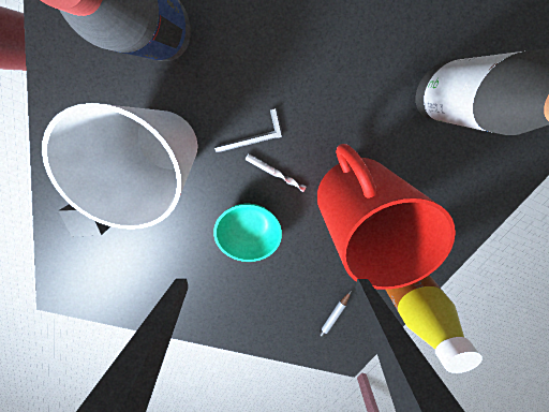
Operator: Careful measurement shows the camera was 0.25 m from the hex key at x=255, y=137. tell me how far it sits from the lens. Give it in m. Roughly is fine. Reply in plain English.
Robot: It's 0.25 m away.
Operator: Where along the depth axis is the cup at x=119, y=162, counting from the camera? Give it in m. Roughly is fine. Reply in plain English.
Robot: 0.22 m.
